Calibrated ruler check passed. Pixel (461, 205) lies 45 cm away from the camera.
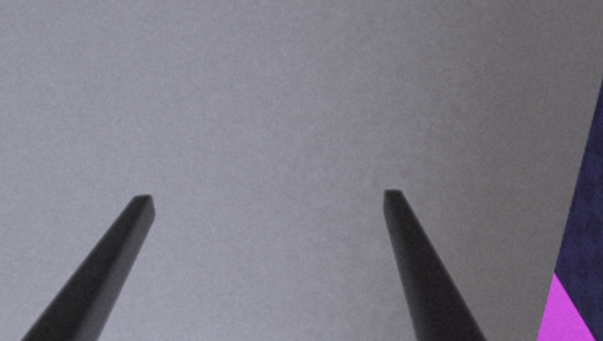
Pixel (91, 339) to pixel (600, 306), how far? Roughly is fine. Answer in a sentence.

I get 91 cm.

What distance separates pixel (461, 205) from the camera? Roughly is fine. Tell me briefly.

Depth: 45 cm.

